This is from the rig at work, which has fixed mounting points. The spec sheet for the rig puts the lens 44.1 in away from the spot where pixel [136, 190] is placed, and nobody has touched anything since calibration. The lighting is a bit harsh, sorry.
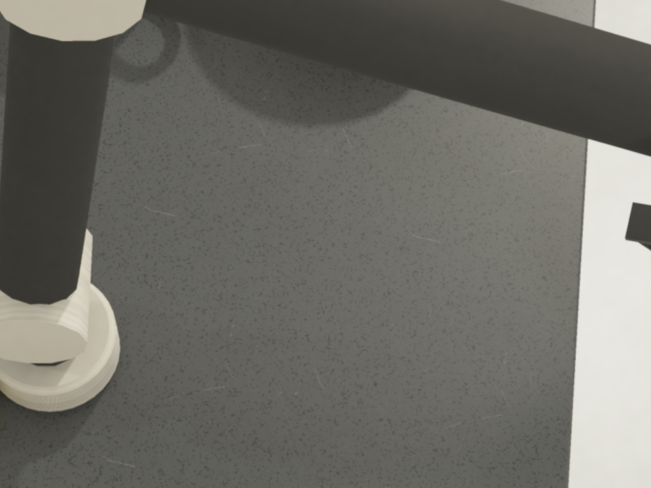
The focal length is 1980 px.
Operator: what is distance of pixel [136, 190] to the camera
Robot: 44.1 in.
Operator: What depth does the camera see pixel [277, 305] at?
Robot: 42.9 in.
